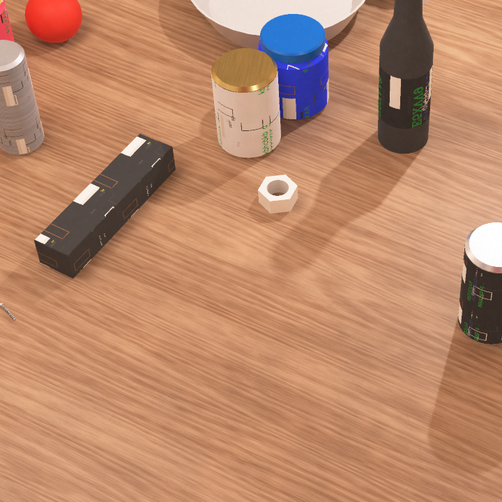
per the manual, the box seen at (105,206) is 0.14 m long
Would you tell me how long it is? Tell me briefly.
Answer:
Using the given value, 0.14 m.
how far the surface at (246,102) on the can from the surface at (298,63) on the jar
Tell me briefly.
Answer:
Straight line: 0.06 m.
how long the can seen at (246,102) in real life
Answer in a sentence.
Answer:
It's 0.09 m long.
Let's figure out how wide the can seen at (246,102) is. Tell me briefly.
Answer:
0.05 m
